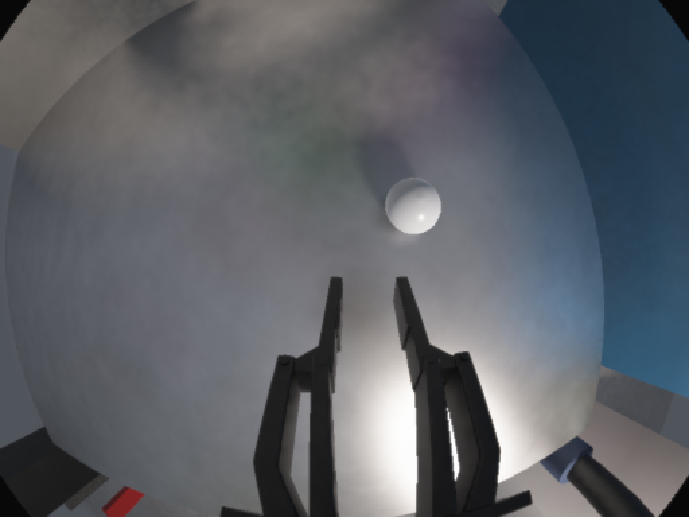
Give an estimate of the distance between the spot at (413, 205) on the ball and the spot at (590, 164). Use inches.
21.4 inches.
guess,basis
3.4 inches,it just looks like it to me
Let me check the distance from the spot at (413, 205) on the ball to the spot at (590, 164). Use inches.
21.4 inches.
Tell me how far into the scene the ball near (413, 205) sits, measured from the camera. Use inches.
7.4 inches.
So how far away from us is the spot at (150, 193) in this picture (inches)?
9.4 inches.
